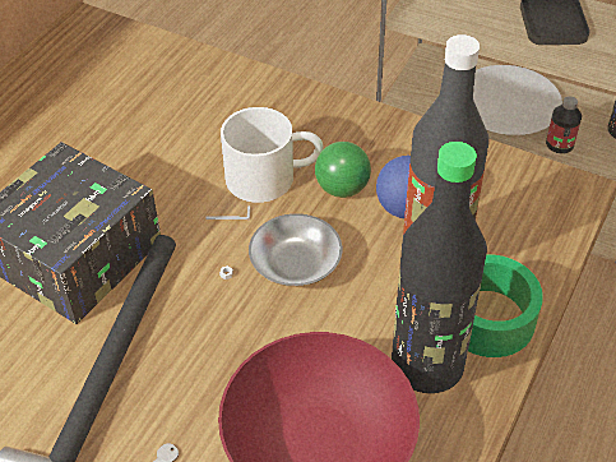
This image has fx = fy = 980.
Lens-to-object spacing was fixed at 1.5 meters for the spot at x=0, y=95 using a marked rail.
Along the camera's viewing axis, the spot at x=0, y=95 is 1.5 meters out.
